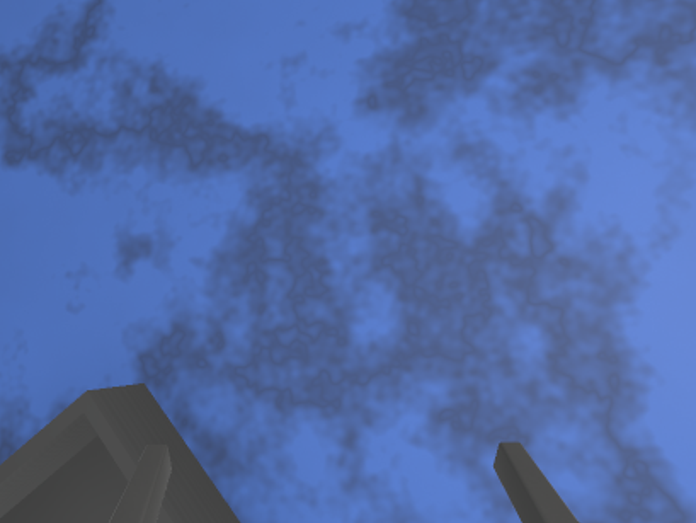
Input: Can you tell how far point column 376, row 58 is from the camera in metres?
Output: 0.195
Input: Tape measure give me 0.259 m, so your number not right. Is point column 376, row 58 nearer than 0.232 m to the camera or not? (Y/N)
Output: N
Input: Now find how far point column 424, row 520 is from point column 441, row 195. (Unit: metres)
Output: 0.158
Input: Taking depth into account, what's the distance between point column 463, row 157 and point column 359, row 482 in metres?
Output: 0.17
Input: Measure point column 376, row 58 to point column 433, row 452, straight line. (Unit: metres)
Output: 0.206
